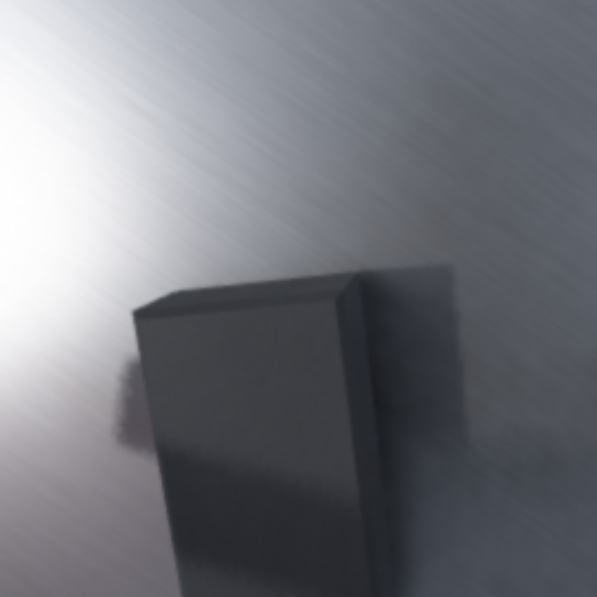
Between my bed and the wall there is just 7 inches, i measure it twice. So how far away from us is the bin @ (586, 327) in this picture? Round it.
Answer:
5 inches.
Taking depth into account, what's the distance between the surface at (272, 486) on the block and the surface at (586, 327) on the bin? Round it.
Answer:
2 inches.
